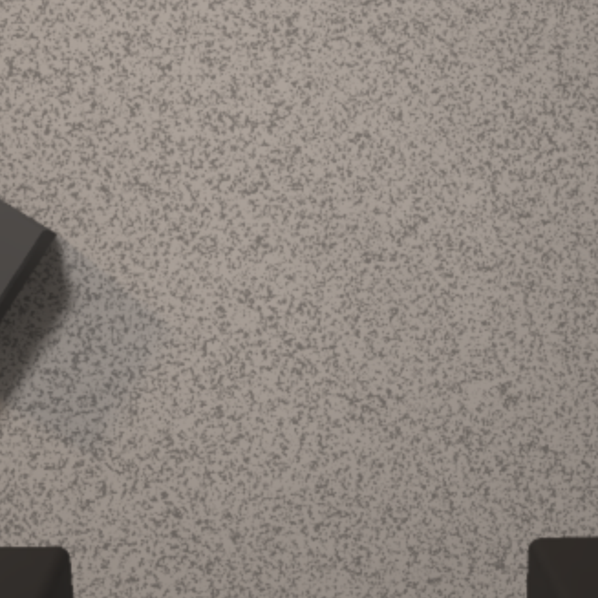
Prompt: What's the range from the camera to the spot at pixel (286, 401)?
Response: 35.3 cm from the camera.

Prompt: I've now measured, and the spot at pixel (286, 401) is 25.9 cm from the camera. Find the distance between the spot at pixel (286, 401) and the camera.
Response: That's 25.9 cm.

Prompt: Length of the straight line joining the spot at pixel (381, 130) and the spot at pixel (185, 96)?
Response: 6.1 cm

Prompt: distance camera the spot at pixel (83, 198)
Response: That's 24.7 cm.

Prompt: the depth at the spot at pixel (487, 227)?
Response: Depth: 26.9 cm.

